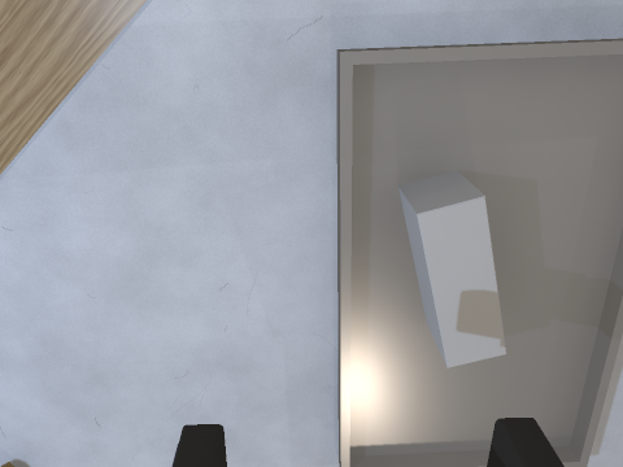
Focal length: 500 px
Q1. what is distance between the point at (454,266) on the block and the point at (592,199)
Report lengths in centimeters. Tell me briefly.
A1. Close to 8.7 centimeters.

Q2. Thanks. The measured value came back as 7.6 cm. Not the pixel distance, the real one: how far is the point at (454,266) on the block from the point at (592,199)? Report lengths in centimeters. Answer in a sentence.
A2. The answer is 7.6 centimeters.

